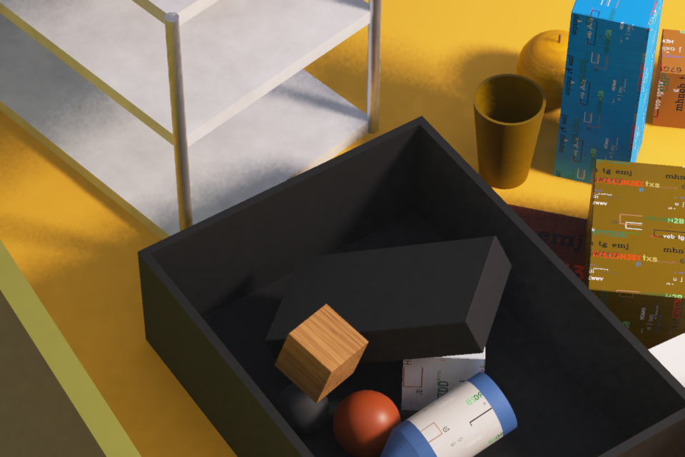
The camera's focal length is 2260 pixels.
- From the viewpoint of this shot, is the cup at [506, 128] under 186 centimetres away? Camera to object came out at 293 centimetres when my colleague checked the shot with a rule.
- no
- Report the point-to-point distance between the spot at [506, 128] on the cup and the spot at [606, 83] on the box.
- Straight line: 14 centimetres.
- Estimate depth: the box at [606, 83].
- 290 centimetres.
